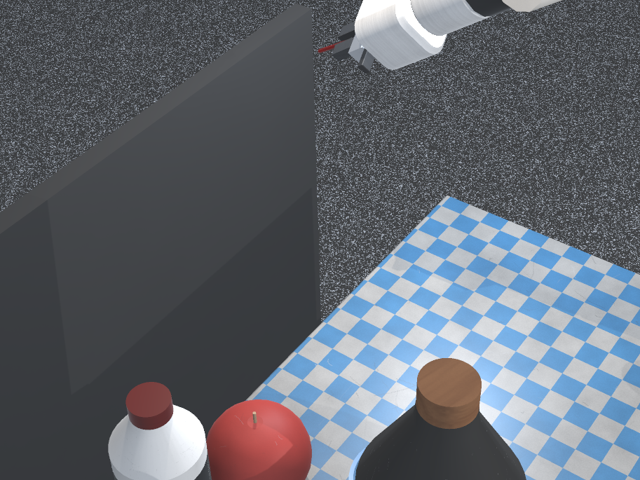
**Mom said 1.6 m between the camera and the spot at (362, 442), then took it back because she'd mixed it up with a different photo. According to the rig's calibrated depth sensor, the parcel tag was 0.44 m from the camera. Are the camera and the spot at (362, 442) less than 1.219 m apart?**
Yes.

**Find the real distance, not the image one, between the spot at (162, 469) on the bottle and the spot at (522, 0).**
0.412 m.

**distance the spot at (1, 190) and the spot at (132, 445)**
1.952 m.

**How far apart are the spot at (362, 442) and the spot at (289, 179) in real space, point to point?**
0.385 m.

